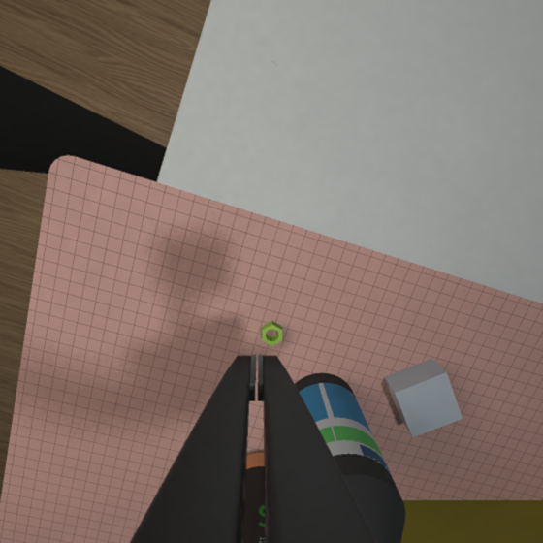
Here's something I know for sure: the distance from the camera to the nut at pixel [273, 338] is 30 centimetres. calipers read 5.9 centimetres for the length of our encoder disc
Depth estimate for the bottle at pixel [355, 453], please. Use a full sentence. The depth at the bottle at pixel [355, 453] is 21.7 centimetres.
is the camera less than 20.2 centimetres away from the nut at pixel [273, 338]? no
